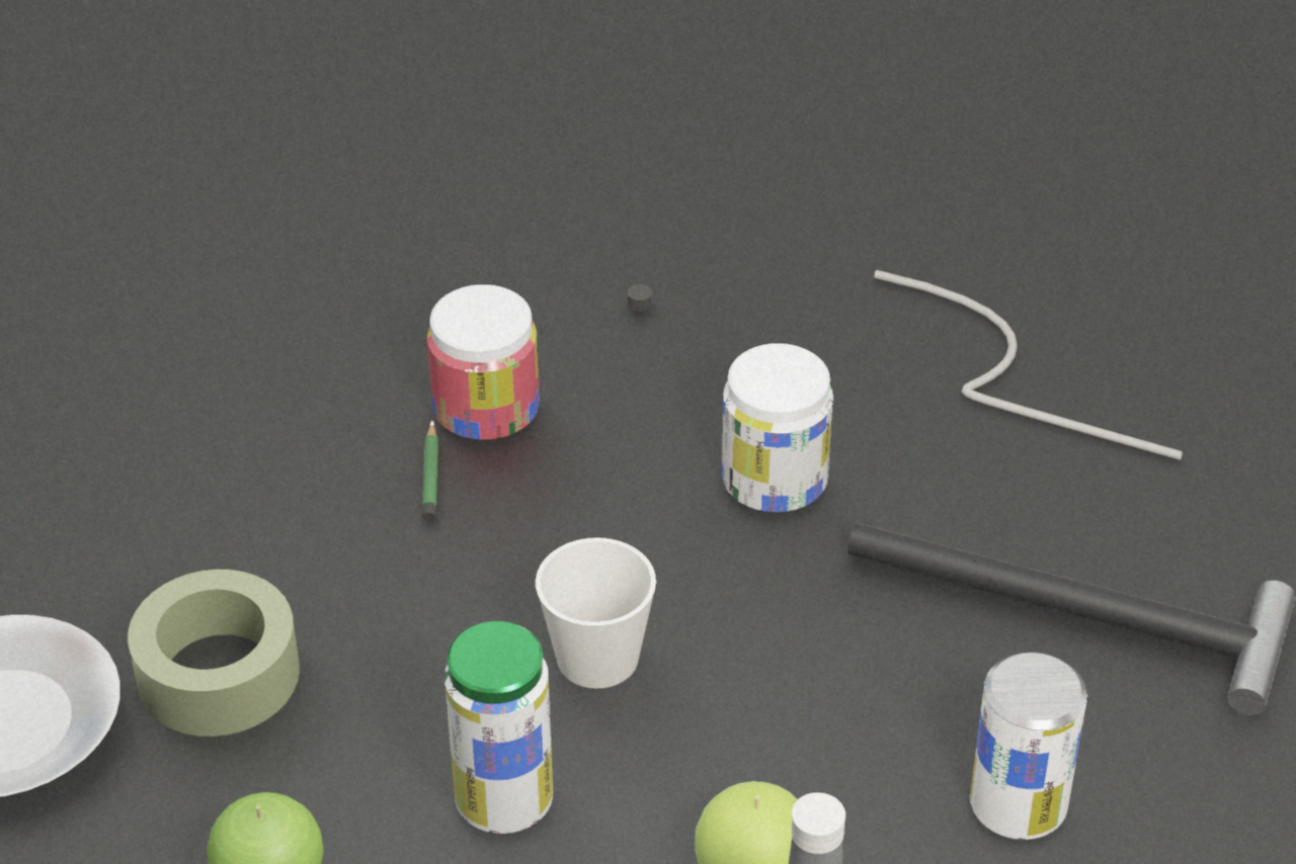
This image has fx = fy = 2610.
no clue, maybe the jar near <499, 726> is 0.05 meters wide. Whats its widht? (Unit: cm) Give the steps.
Depth ≈ 169.4 cm
Opposite edges: (450, 730), (549, 724)
Size in the image = sqrt((549 - 450)^2 + (730 - 724)^2) = 99 px
Real size = depth * size in the image / focal length = 169.4 * 99 / 2610 = 6.4 cm
